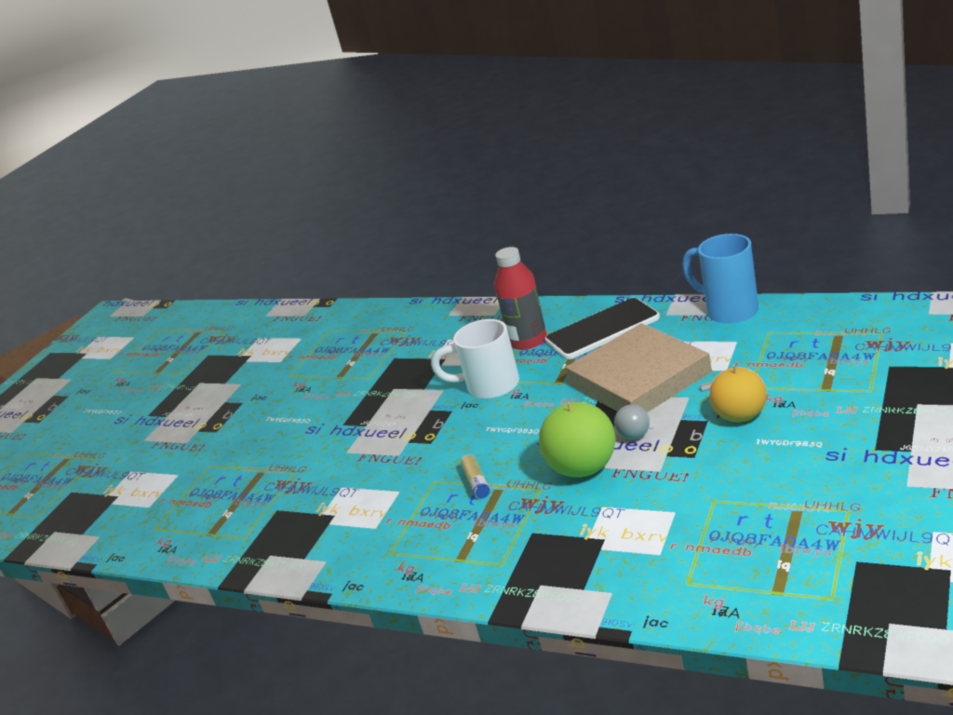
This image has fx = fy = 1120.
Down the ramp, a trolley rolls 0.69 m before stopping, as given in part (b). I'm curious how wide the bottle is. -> roughly 0.05 m
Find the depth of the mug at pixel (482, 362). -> The mug at pixel (482, 362) sits about 1.39 m away.
